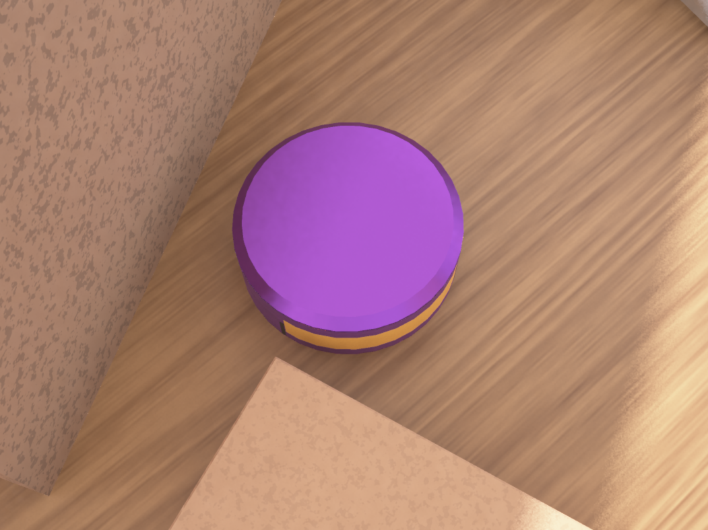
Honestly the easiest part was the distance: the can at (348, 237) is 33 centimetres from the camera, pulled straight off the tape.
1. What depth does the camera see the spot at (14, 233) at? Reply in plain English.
The depth is 24.8 centimetres.
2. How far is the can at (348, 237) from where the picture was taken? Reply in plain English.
You said it's 33 centimetres.
